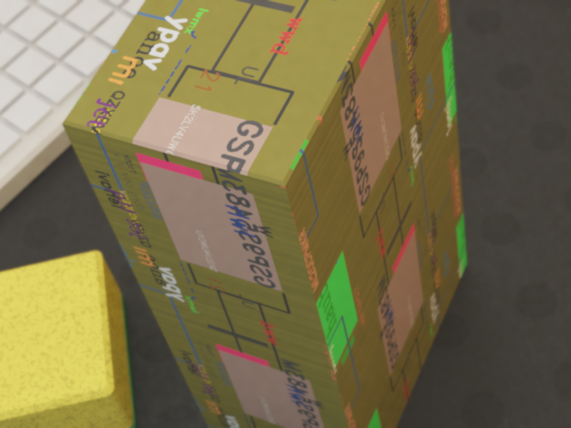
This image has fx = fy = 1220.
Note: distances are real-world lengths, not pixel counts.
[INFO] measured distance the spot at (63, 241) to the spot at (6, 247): 2.5 cm
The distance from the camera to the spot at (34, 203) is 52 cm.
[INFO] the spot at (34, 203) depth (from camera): 52 cm
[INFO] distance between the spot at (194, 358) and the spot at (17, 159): 17 cm
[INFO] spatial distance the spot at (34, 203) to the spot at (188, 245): 21.4 cm
